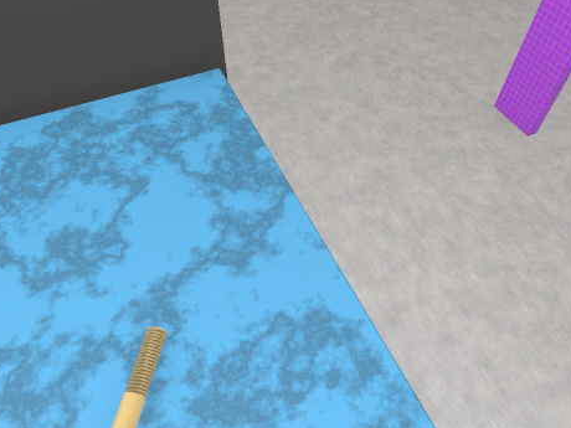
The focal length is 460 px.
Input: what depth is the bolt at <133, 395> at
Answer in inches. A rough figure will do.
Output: 16 inches
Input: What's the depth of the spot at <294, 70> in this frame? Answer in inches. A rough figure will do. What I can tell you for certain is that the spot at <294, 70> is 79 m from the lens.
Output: That 79 m doesn't fit this picture. I'd estimate 79 inches.
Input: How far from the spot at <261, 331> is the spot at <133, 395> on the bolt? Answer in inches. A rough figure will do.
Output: 5 inches
